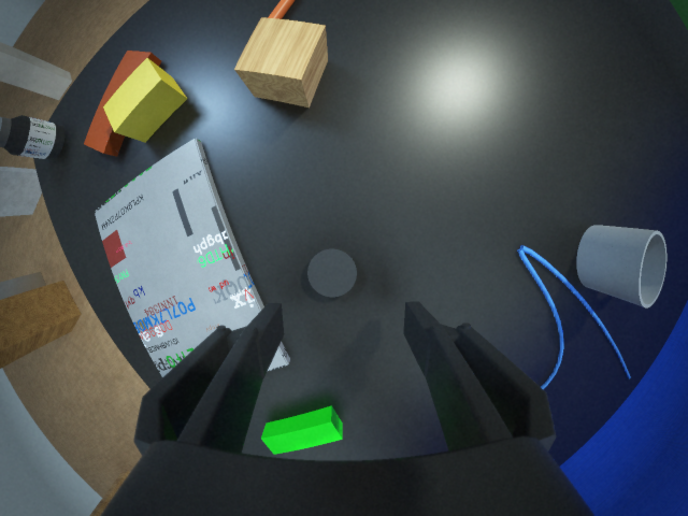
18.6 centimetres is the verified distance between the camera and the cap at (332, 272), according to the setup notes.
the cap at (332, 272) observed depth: 18.6 centimetres
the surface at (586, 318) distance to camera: 20.9 centimetres
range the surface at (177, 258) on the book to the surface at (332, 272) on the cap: 12.1 centimetres
